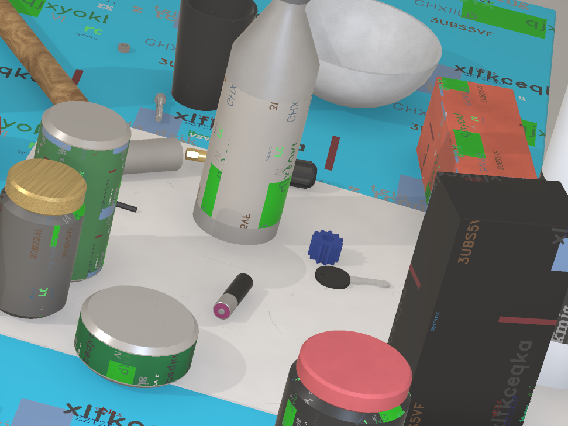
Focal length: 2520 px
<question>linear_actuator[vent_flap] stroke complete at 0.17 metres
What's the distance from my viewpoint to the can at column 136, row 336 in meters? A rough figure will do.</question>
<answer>1.8</answer>
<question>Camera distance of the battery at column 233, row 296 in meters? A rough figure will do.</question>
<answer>1.9</answer>
